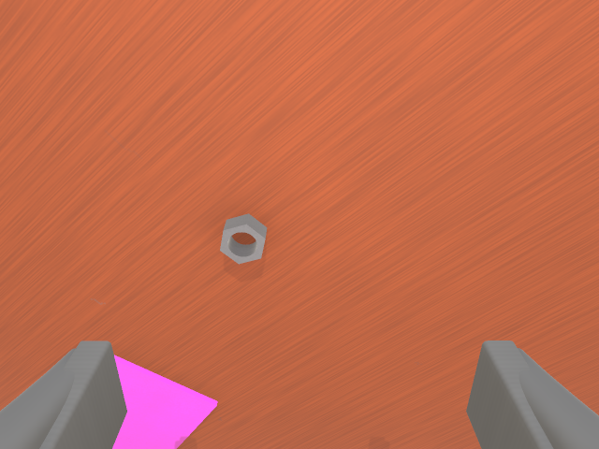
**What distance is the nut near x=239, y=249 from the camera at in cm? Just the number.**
14.1

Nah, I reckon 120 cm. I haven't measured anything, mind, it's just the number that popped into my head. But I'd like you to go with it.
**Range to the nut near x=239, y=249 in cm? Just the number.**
14.1

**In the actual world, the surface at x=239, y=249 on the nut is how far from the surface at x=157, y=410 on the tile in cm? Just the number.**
8.8

